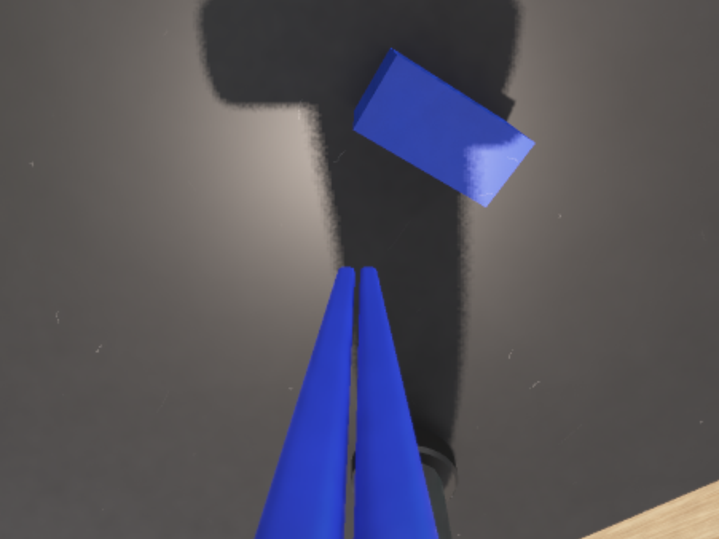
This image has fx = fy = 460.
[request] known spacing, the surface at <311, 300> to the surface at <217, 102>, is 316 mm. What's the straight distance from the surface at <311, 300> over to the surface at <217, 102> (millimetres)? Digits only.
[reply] 316
